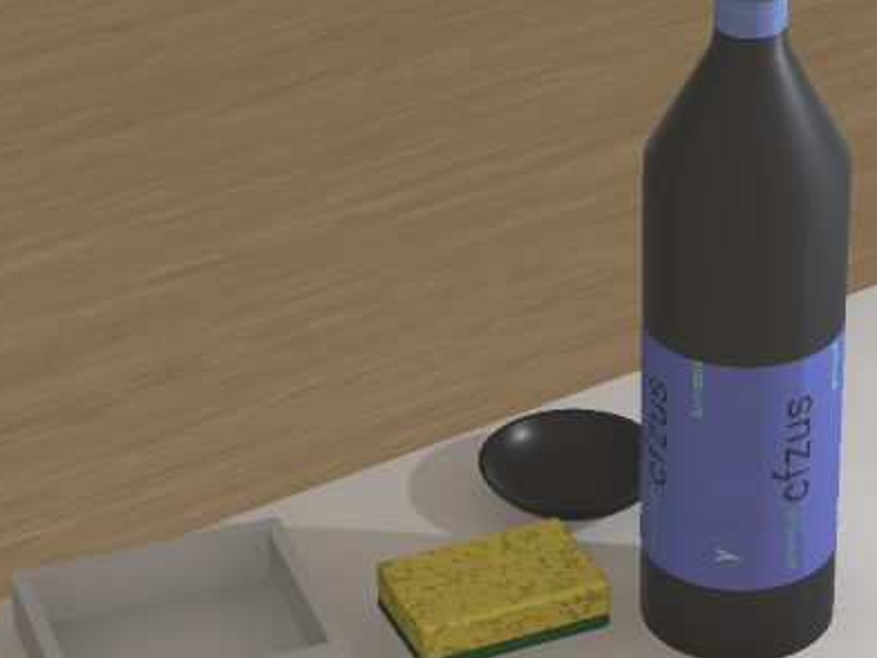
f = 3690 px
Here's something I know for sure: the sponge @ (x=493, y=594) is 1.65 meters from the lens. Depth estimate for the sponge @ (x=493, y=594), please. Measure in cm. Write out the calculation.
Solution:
Distance ≈ 165.0 cm (as stated)
No estimate is needed, so the answer is 165.0 cm.
